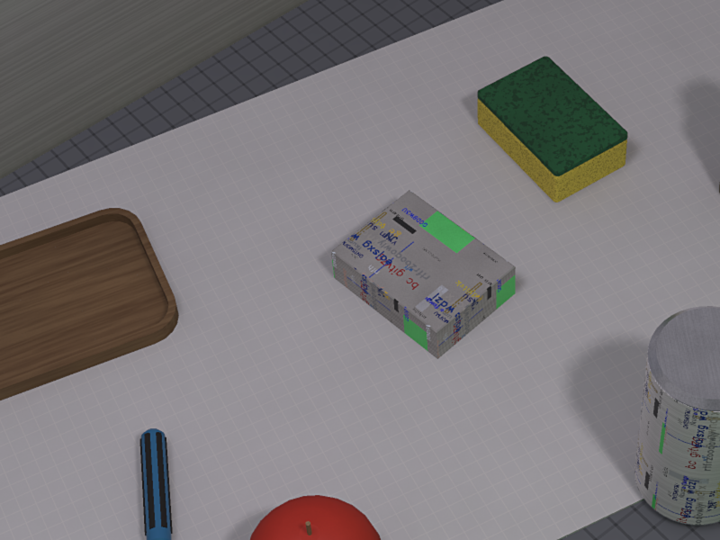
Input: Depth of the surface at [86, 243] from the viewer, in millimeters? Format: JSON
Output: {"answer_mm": 1123}
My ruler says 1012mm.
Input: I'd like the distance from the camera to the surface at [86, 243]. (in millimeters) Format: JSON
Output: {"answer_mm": 1012}
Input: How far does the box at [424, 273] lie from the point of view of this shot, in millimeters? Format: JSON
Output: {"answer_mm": 954}
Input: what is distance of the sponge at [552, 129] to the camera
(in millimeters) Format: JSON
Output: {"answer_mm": 1009}
